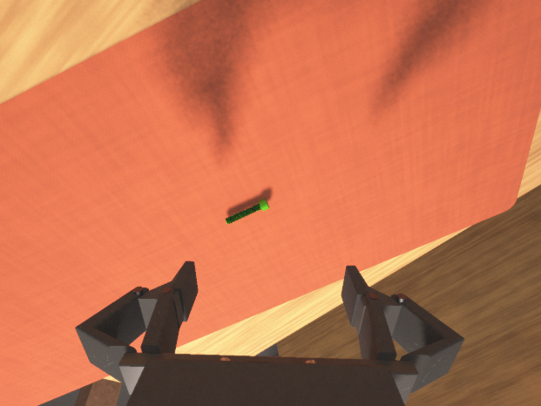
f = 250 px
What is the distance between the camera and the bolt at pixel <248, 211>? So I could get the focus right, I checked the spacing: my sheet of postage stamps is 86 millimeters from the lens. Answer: 203 millimeters.
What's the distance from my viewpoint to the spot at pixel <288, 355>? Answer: 649 millimeters.
